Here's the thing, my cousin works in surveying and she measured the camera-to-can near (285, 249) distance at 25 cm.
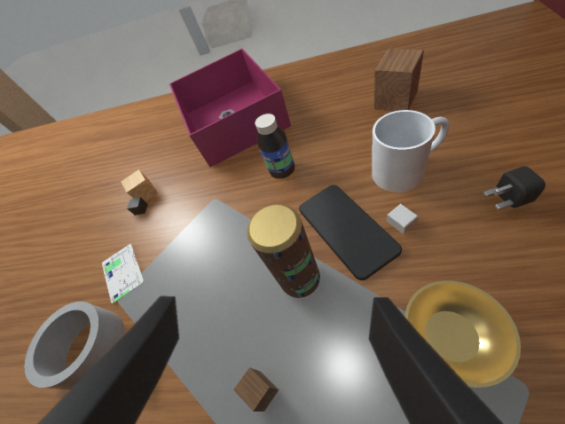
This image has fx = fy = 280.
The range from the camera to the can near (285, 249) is 25 cm.
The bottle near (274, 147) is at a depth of 42.3 cm.
